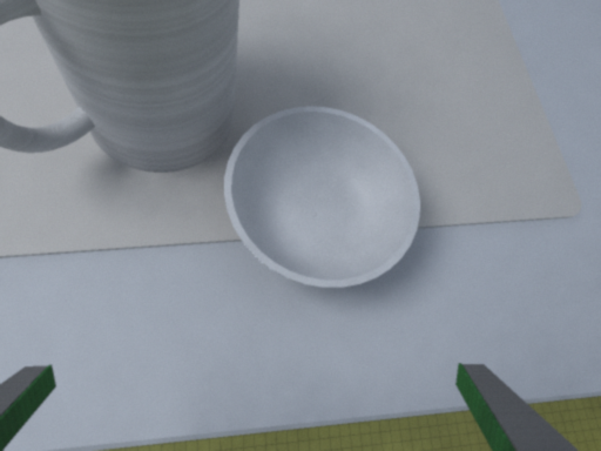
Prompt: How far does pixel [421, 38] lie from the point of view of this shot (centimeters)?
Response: Looks like 26.8 cm.

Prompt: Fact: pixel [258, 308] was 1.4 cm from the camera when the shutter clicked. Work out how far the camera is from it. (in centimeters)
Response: I think there's been a mix-up: it looks like 18.8 cm, not 1.4 cm.

